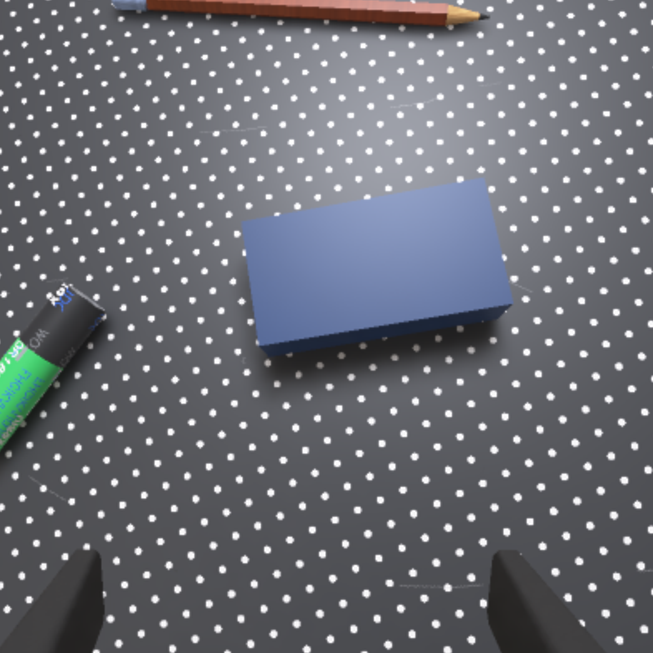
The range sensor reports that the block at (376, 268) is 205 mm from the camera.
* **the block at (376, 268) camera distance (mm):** 205
